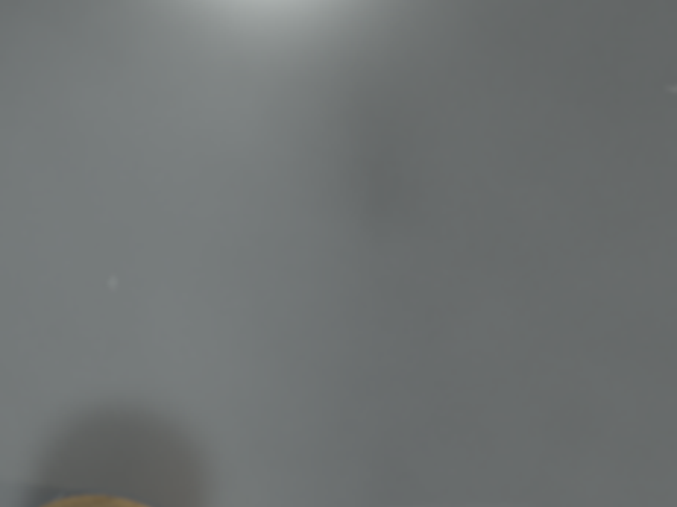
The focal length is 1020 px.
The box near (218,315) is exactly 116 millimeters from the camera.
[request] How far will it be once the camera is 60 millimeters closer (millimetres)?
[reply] 56 millimeters
